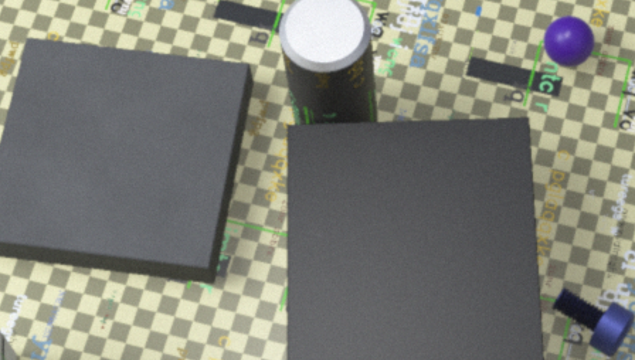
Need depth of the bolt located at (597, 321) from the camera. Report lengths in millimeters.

1058 mm

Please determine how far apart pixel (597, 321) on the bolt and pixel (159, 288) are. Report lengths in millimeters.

270 mm

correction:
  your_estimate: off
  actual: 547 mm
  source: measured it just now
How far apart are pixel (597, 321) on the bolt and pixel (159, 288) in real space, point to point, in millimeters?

547 mm

